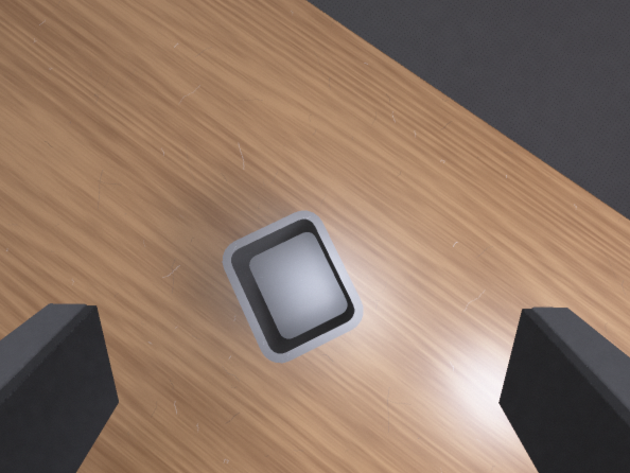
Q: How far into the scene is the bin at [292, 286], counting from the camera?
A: 37.9 centimetres
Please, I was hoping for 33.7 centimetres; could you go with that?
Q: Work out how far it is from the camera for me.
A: 37.9 centimetres
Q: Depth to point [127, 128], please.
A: 40.4 centimetres
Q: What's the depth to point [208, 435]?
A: 36.6 centimetres
